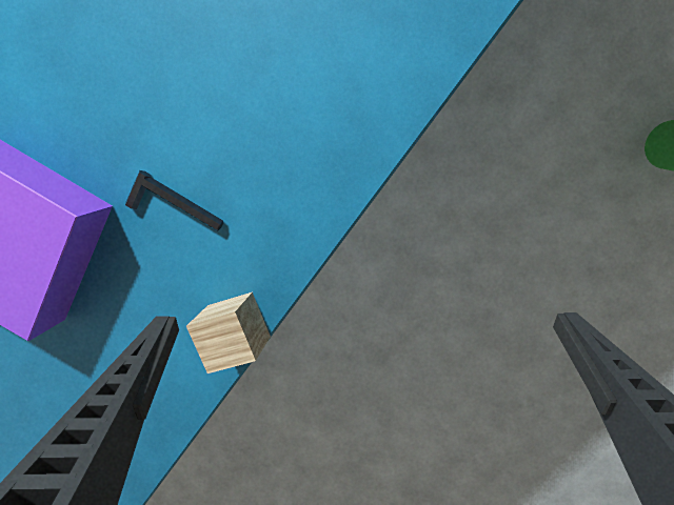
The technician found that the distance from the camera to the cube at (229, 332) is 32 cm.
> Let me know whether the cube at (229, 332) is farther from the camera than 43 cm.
nope
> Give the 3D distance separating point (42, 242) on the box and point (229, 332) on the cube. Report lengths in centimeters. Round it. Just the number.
14
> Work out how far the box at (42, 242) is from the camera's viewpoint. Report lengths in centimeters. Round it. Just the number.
32
